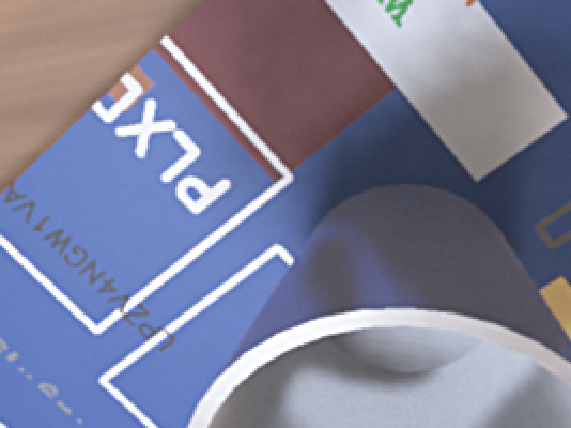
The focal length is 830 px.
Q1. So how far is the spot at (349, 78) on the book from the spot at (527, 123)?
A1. approx. 1.7 in

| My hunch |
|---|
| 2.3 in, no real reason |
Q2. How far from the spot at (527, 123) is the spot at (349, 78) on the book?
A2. approx. 1.7 in

